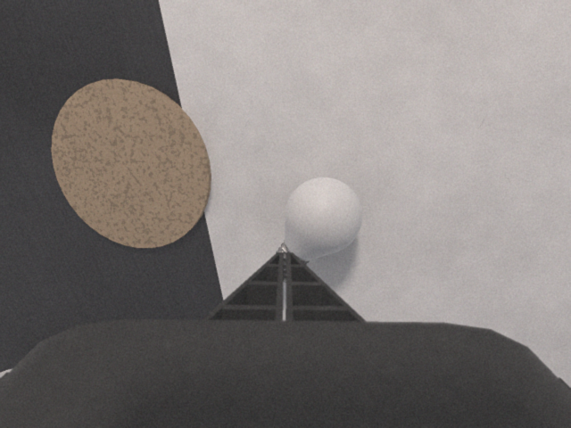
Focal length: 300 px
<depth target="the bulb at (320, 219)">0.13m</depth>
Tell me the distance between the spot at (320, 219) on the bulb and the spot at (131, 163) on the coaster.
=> 0.116m
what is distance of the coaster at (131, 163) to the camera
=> 0.172m
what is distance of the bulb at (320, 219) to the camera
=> 0.13m
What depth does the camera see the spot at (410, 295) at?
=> 0.175m
